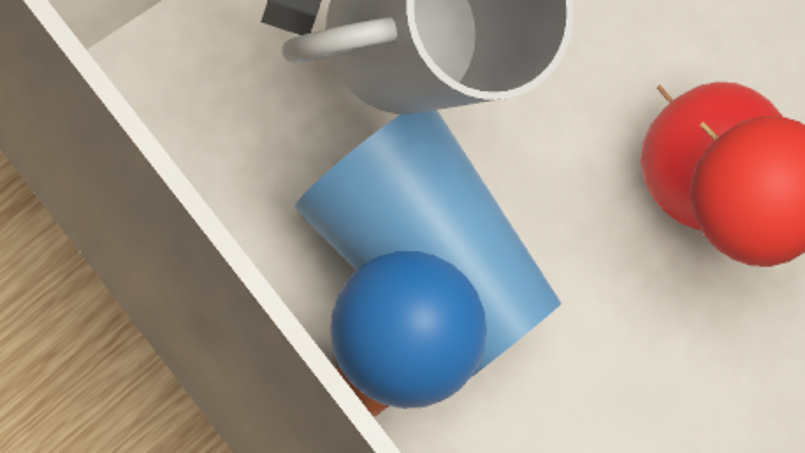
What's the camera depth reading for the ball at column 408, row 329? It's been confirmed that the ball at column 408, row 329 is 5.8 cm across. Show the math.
Physical size ≈ 5.8 cm (given)
Edges: (331, 330), (485, 330)
Size in the image = 485 - 331 = 154 px
Focal length ≈ 1960 px
Distance from the camera = focal length · physical size / size in the image = 1960 · 5.8 / 154 = 73.8 cm
